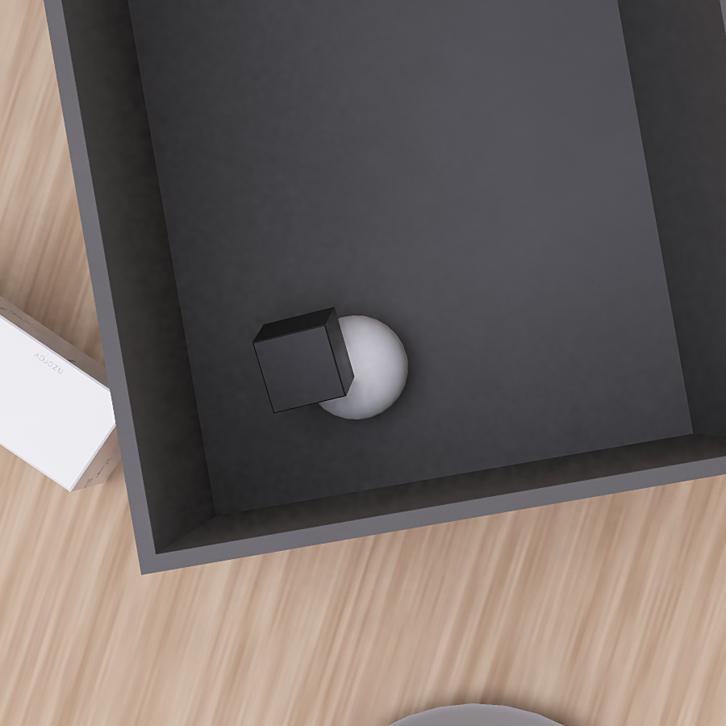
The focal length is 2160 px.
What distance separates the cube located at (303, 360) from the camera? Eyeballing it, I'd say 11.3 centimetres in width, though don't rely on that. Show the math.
Physical size ≈ 3.3 cm
Edge pixels: (262, 370), (346, 349)
Apparent size = √((346 − 262)² + (370 − 349)²) = 87 px
Distance from the camera = focal length × physical size / apparent size = 2160 × 3.3 / 87 = 81.9 cm
